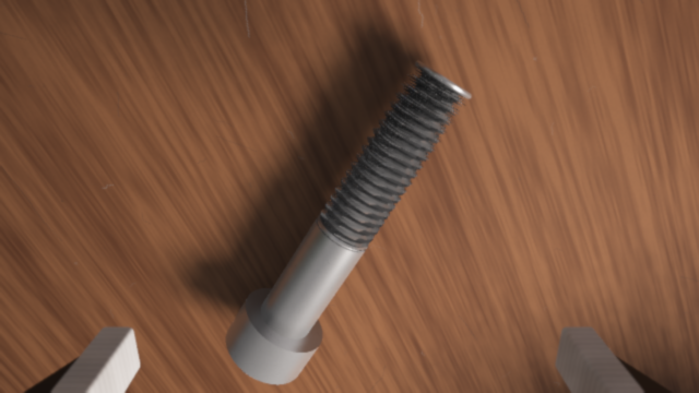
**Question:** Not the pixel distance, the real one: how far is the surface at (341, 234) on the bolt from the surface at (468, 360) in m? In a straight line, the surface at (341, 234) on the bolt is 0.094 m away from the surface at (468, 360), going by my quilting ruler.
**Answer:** 0.094 m.

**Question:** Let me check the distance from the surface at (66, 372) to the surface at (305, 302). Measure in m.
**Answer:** 0.08 m.

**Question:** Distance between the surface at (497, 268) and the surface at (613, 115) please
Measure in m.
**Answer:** 0.069 m.

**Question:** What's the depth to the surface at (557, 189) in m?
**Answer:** 0.169 m.

